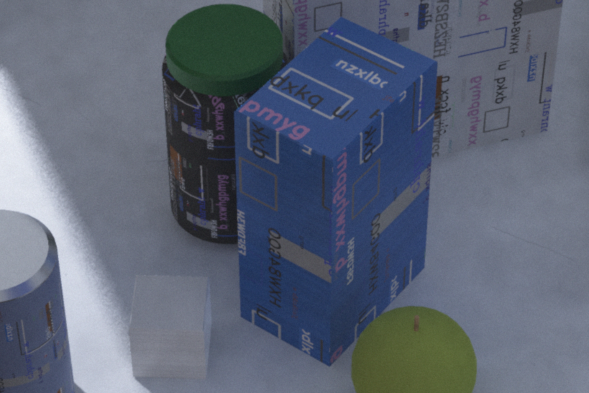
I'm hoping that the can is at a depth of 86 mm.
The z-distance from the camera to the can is 1026 mm.
